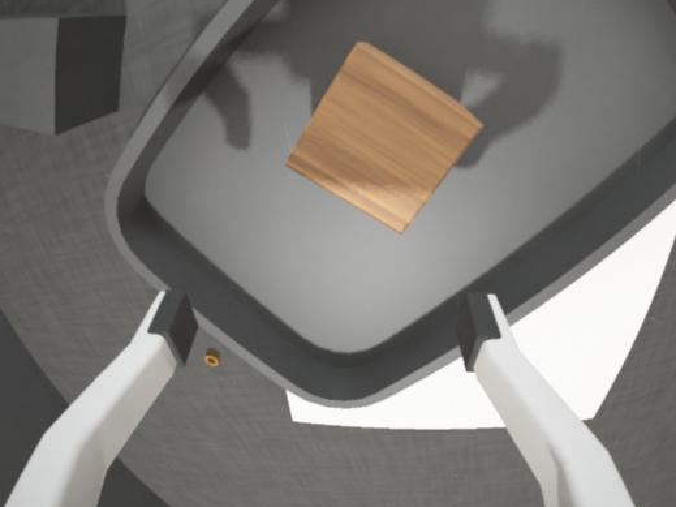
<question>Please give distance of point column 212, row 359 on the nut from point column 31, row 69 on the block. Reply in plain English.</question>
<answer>Measured point to point, point column 212, row 359 on the nut and point column 31, row 69 on the block are 214 millimeters apart.</answer>
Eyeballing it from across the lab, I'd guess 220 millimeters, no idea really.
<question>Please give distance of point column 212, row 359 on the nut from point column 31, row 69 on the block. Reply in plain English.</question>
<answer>The 3D distance between point column 212, row 359 on the nut and point column 31, row 69 on the block comes to 214 millimeters.</answer>
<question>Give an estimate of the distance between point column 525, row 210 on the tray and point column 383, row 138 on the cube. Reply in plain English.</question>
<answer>In the real scene, point column 525, row 210 on the tray and point column 383, row 138 on the cube are separated by 96 millimeters, point to point.</answer>
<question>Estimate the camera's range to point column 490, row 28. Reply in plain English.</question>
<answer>The distance between the lens and point column 490, row 28 is 138 millimeters.</answer>
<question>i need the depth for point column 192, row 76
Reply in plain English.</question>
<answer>The depth of point column 192, row 76 is 139 millimeters.</answer>
